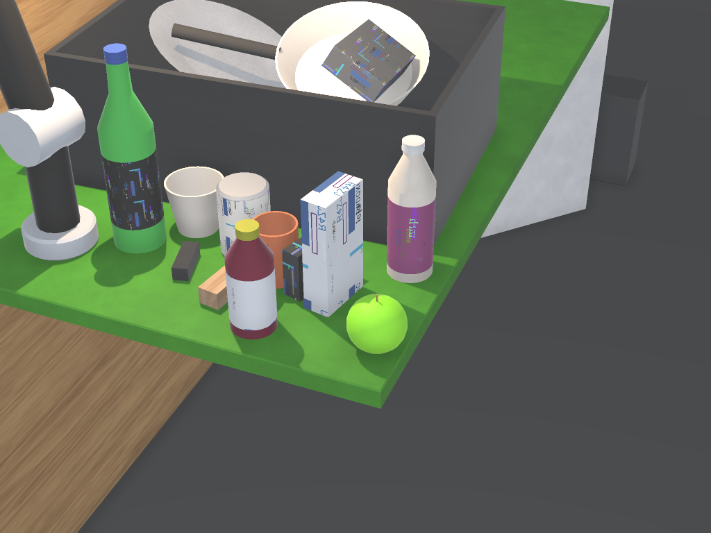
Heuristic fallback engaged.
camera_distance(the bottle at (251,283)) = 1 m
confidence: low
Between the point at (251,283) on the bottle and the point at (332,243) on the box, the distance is 0.12 m.
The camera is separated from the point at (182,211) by 1.63 m.
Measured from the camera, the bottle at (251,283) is 1.41 m away.
